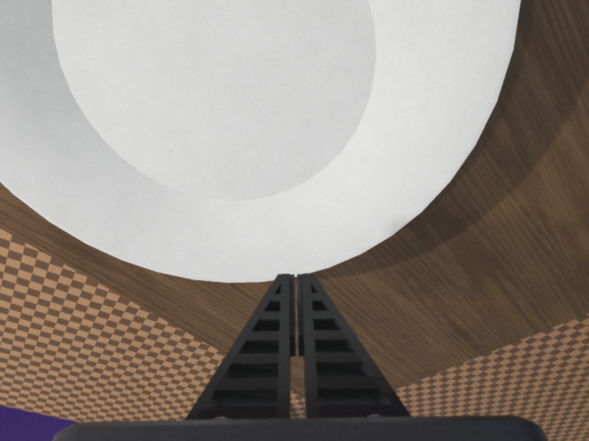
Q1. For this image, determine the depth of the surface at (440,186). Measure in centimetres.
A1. 19.2

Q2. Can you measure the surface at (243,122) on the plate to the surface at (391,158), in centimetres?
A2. 7.7

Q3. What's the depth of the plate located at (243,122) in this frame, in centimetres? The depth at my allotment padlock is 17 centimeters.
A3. 18.5

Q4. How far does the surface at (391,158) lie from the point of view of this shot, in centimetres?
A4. 19

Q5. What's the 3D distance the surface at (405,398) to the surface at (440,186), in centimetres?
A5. 26.5

